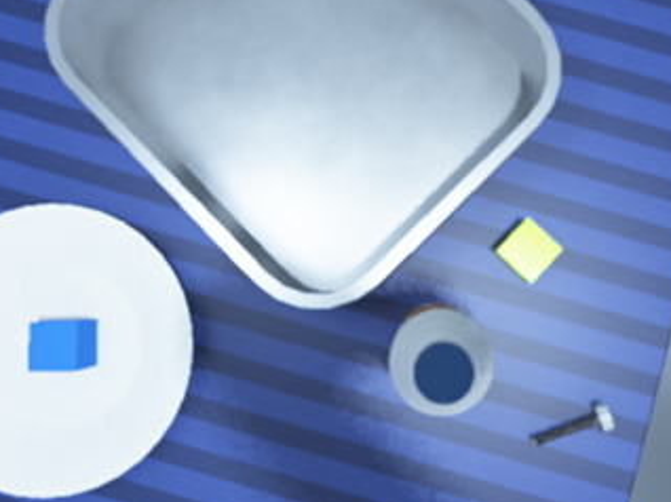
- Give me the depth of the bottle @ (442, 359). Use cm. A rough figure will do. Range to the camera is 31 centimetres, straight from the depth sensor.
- 31 centimetres
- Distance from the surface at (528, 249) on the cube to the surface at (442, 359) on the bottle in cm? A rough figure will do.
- 12 centimetres
